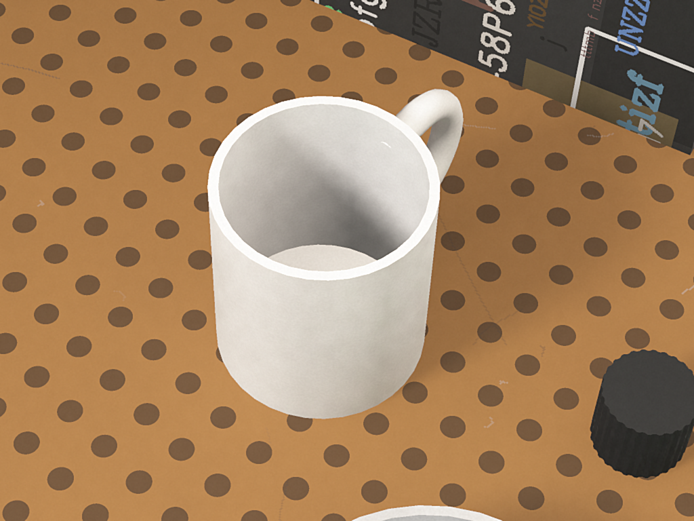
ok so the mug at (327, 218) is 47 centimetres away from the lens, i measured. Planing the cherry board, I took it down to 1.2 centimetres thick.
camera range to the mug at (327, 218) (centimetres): 47
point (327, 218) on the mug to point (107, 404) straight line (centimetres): 7
